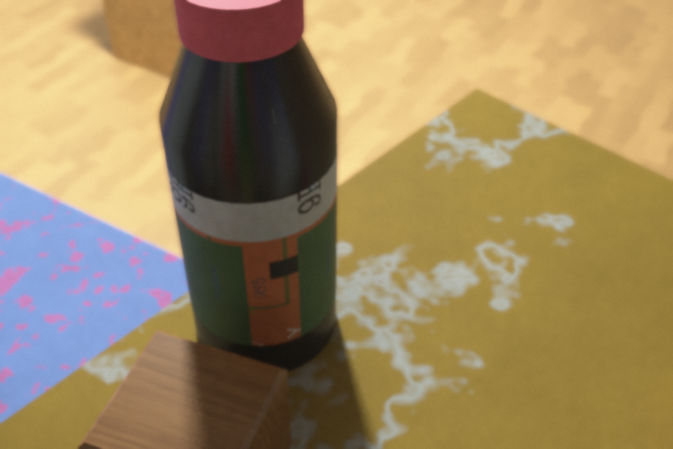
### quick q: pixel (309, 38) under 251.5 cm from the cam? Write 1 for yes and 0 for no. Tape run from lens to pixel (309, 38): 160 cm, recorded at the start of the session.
1.

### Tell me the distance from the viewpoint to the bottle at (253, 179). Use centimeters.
14.1 cm.

